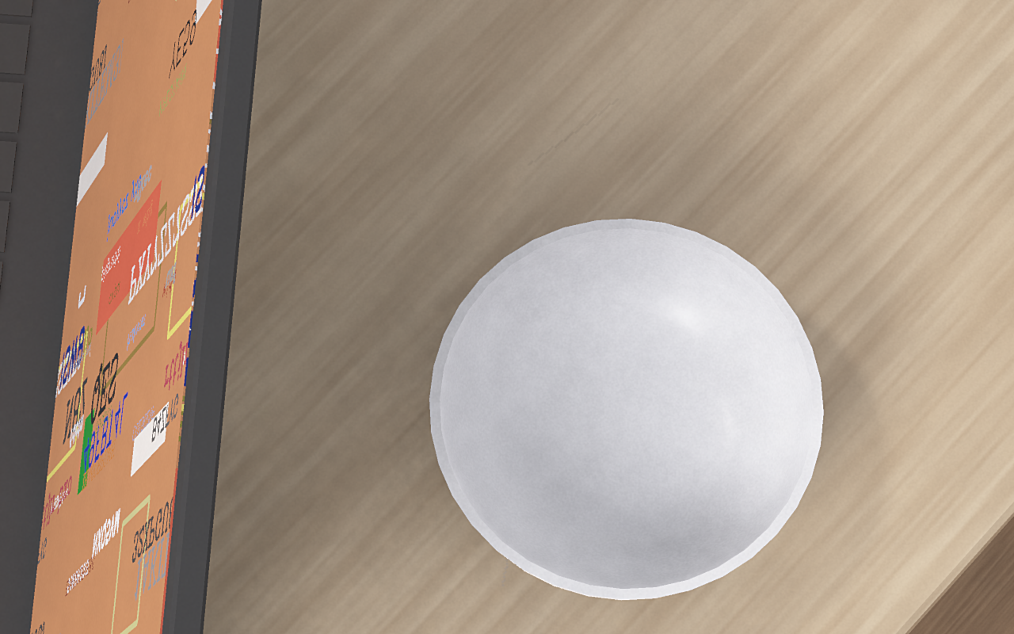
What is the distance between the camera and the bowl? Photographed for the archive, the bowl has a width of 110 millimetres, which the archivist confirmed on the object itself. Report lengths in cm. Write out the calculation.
Real size = 11.0 cm (given)
Edges: (489, 271), (763, 546)
Size in the image = √((763 - 489)² + (546 - 271)²) = 388 px
Focal length ≈ 3340 px
Depth = focal length × real size / size in the image = 3340 × 11.0 / 388 = 94.7 cm
